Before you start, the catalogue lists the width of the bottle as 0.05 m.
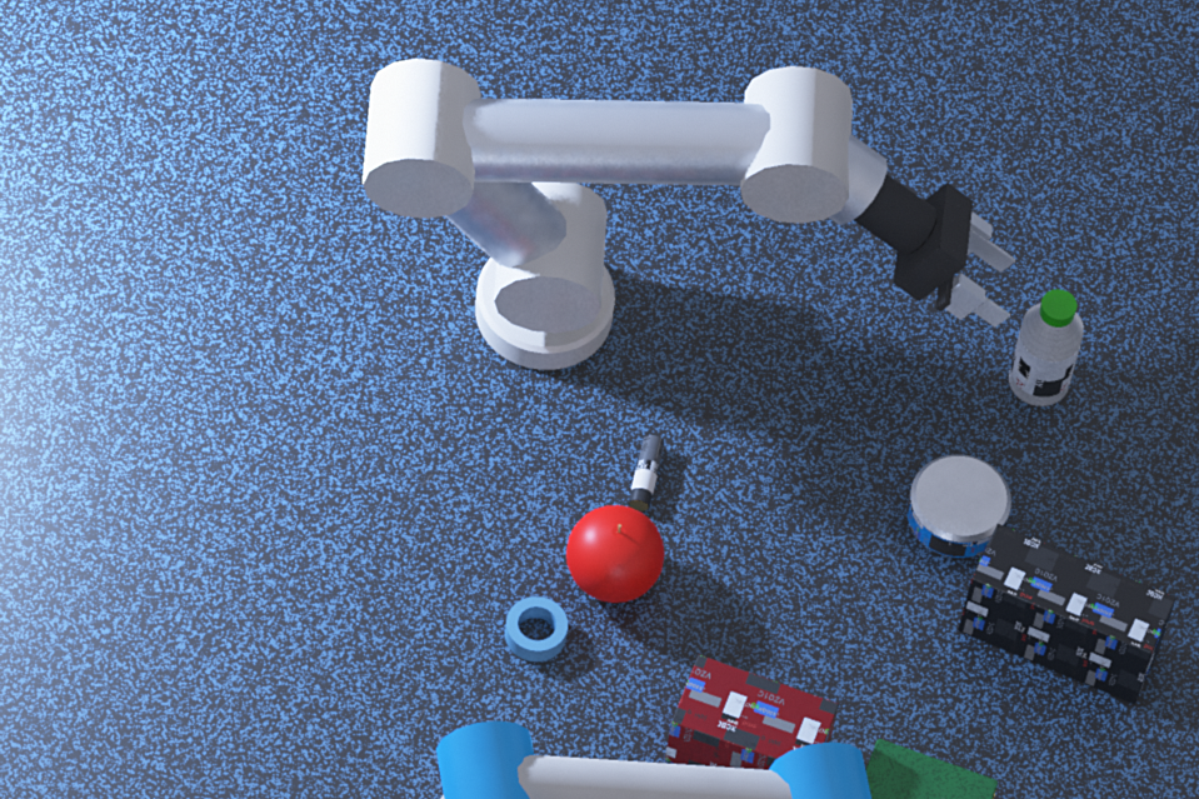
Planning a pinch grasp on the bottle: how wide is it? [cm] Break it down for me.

True size = 5.0 cm, as given
There's nothing to calculate: the width is 5.0 cm.
